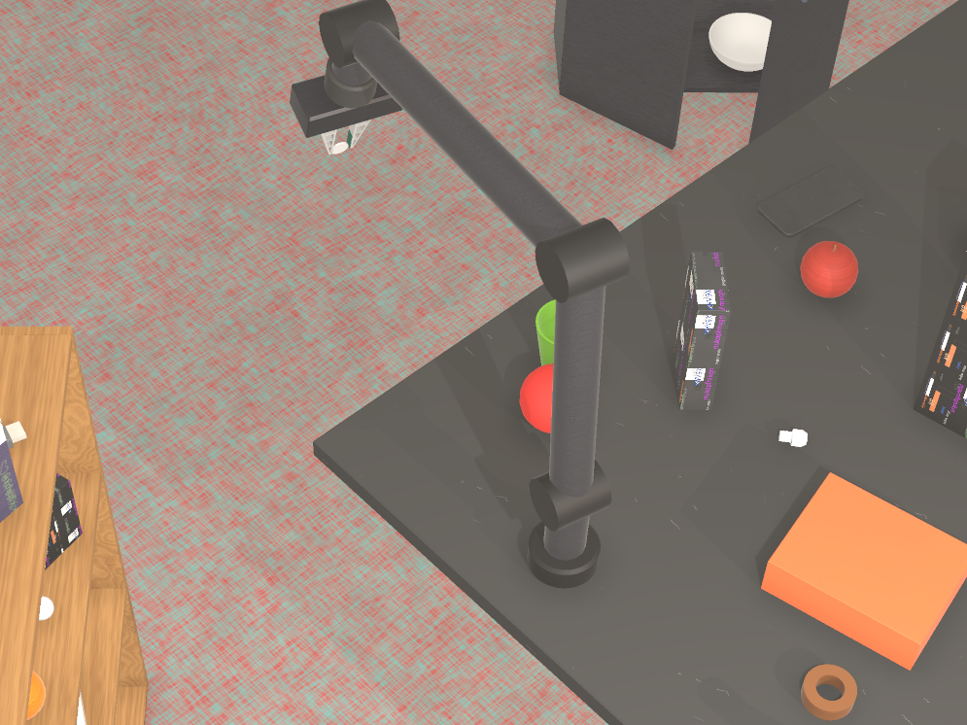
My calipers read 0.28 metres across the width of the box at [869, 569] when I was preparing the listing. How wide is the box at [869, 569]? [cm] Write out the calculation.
Physical size ≈ 28.0 cm (given)
Answer: 28.0 cm
